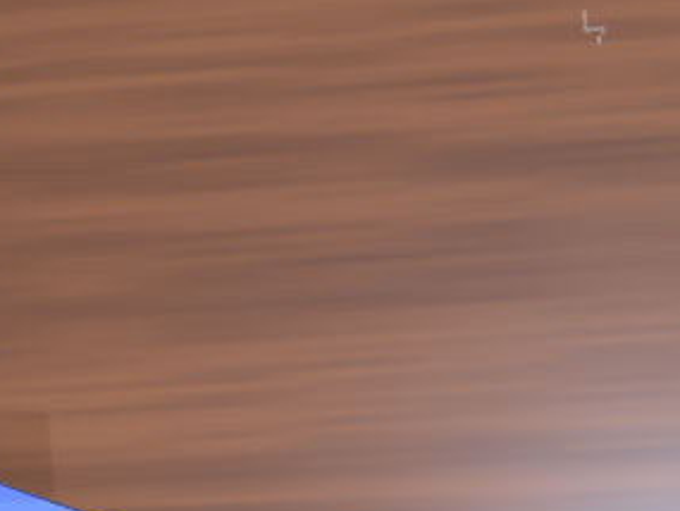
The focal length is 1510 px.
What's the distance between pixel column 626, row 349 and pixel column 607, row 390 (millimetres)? Approx. 6 mm
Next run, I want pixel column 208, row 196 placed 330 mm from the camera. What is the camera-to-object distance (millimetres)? Approx. 209 mm
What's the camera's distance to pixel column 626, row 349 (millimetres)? Approx. 214 mm
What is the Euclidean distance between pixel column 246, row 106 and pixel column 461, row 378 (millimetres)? Approx. 47 mm
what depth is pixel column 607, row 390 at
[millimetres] Approx. 213 mm
